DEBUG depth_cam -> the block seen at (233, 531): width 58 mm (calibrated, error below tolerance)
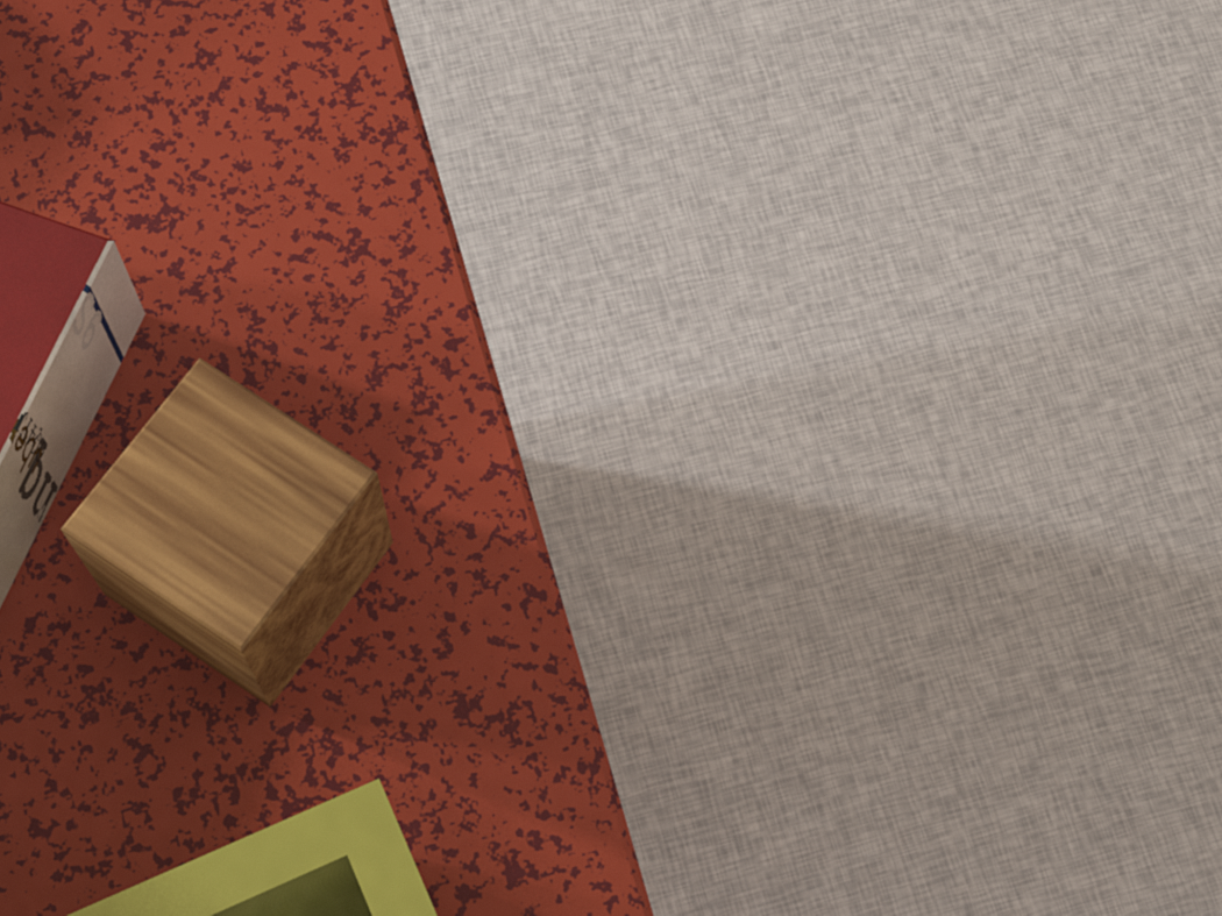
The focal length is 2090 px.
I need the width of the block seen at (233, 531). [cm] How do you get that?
True size ≈ 5.8 cm (from the question)
So the width is 5.8 cm.
